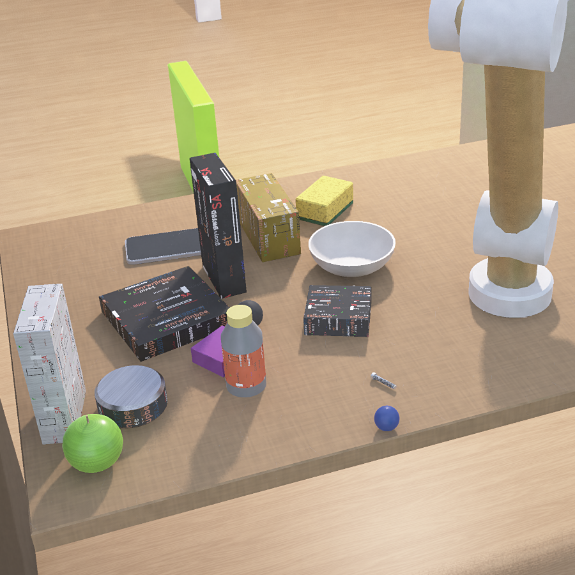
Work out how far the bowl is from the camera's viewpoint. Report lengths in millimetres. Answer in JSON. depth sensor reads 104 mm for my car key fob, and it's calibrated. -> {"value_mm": 1461}
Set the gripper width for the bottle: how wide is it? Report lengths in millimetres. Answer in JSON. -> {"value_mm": 49}
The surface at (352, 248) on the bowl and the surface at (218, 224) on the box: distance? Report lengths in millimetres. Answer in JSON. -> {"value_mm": 245}
